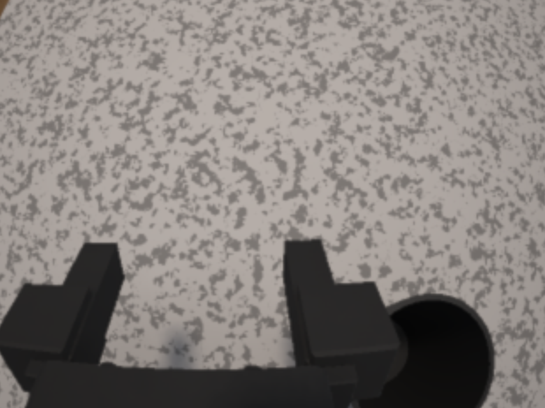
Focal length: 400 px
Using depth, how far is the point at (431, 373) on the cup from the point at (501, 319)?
Measured point to point, the point at (431, 373) on the cup and the point at (501, 319) are 3.6 inches apart.
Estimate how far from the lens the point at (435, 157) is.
The scene depth at the point at (435, 157) is 11.3 inches.
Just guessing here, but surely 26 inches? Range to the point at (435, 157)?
Measured from the camera, the point at (435, 157) is 11.3 inches away.
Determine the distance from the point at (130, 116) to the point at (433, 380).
The point at (130, 116) and the point at (433, 380) are 11 inches apart.
